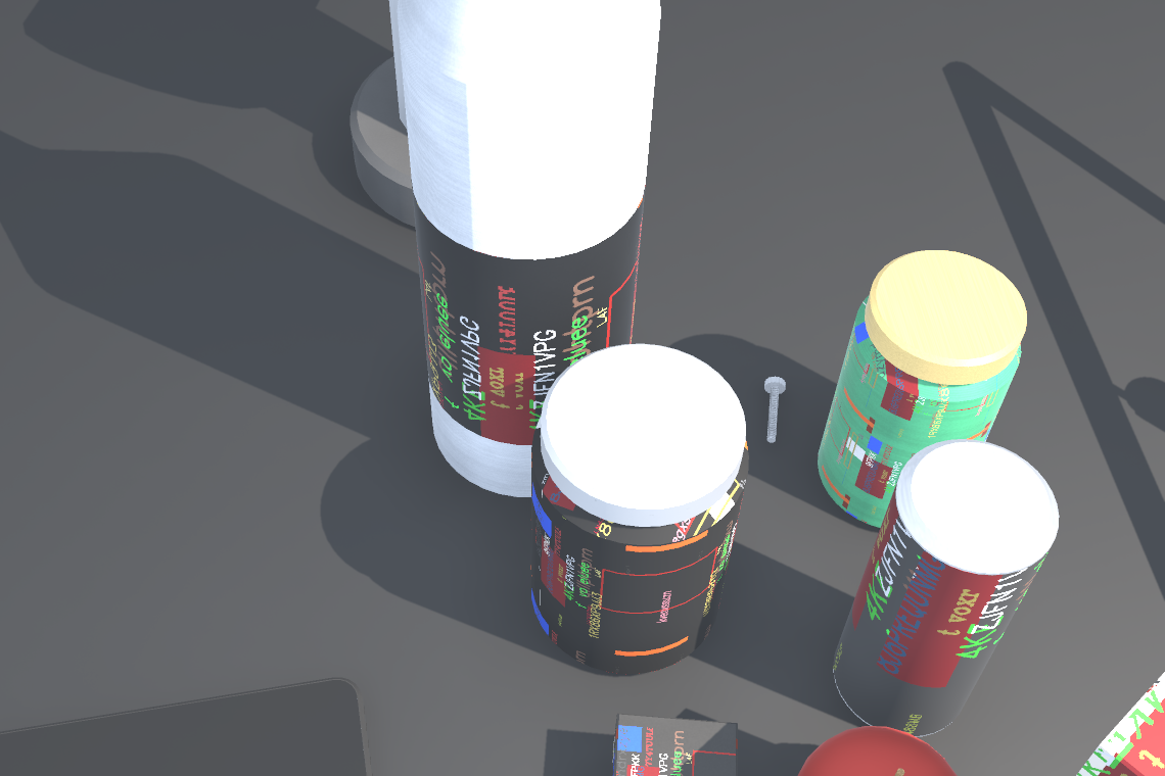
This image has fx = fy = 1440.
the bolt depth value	66.5 centimeters.
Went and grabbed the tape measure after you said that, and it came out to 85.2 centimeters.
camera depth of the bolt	85.2 centimeters.
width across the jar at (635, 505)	9.6 centimeters.
